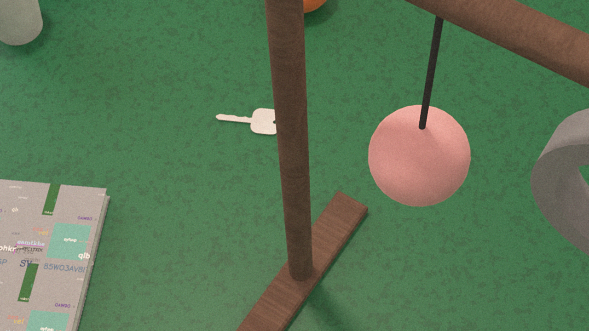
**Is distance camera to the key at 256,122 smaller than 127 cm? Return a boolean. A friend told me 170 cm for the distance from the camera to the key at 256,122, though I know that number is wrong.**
true

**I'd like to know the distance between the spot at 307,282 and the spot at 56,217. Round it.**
22 cm

